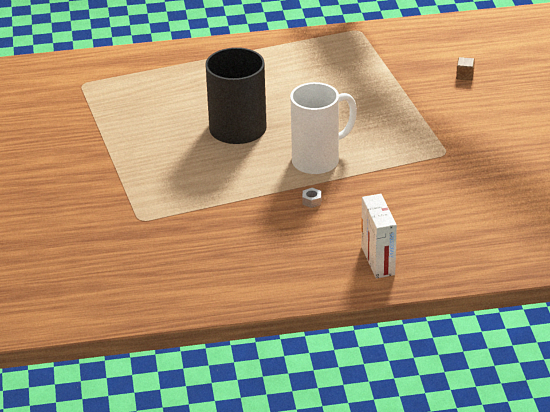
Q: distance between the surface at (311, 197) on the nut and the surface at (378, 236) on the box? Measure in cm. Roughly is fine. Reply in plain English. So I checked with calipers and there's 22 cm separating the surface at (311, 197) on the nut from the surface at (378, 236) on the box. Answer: Straight line: 22 cm.
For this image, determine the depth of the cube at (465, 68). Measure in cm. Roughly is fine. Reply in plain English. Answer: It's 288 cm away.
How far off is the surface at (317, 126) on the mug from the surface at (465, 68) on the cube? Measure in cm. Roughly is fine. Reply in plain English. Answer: Straight line: 39 cm.
